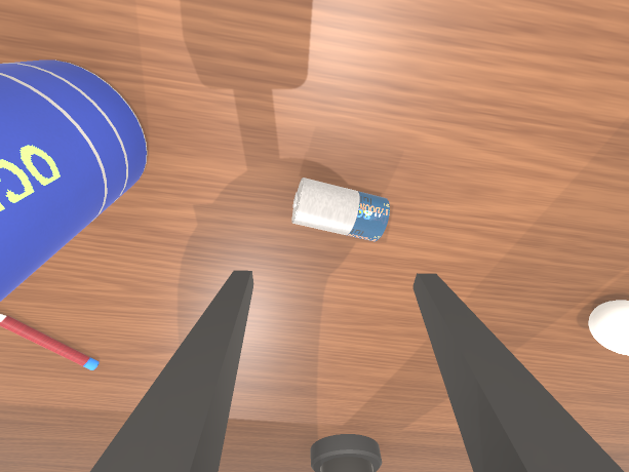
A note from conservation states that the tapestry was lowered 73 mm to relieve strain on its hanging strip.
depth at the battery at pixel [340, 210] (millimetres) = 159
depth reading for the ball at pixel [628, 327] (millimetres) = 212
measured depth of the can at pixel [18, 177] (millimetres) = 84
